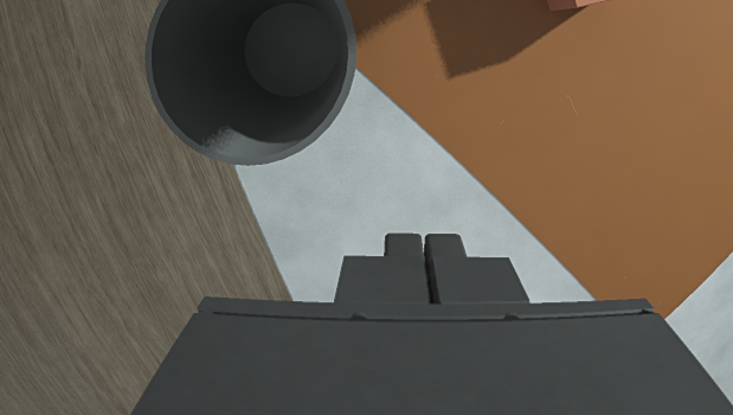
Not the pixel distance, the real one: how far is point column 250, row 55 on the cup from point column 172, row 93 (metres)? Around 0.078 metres, point to point.
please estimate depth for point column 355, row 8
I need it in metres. Around 0.229 metres.
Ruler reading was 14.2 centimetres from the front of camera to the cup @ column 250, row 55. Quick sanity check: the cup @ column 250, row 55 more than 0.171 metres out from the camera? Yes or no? No.
